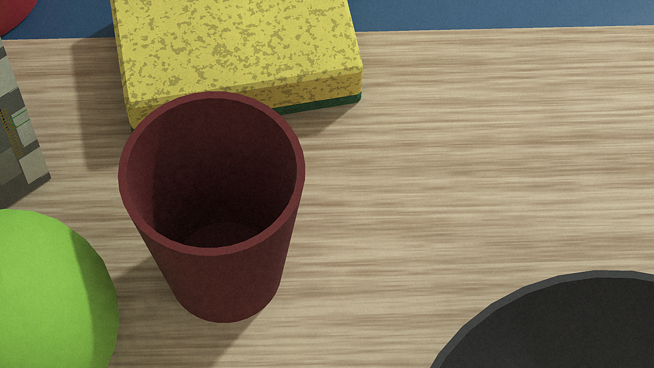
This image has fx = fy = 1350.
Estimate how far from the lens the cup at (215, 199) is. 545 millimetres
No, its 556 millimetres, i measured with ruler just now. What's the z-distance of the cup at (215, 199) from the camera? 556 millimetres
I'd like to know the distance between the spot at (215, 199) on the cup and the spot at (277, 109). 61 millimetres
